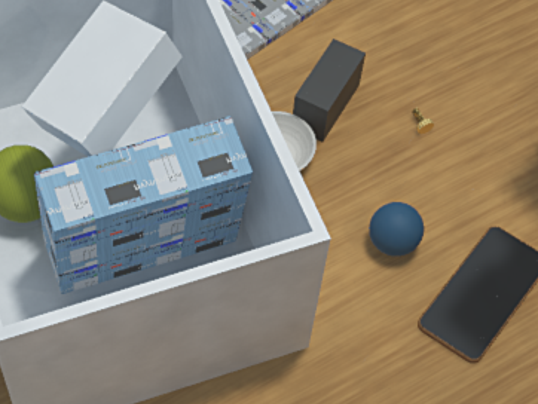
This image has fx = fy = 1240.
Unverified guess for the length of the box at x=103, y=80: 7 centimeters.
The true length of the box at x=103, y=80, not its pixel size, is 13.5 centimeters.
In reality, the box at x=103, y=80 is 9.4 centimeters wide.
